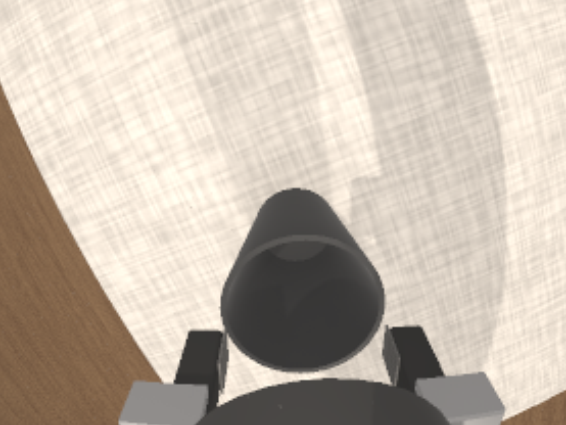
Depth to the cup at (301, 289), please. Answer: Approx. 303 millimeters
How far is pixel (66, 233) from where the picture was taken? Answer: Approx. 1051 millimeters
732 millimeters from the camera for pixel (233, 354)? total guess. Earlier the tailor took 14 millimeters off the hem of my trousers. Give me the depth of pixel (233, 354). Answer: Approx. 369 millimeters
